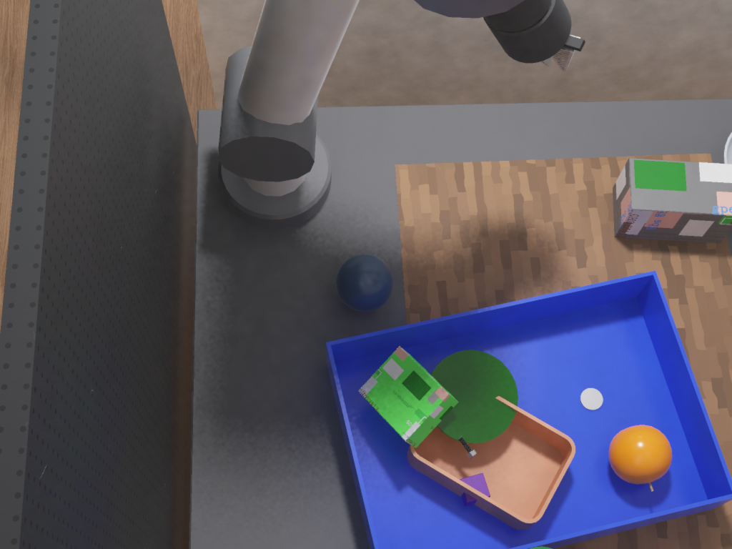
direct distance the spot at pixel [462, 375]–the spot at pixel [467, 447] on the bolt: 0.079 metres
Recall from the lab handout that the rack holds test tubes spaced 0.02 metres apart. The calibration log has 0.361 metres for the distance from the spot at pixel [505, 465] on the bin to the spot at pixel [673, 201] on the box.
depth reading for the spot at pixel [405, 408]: 1.121 metres
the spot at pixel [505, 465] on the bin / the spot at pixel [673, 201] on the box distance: 0.361 metres
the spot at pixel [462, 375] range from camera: 1.161 metres
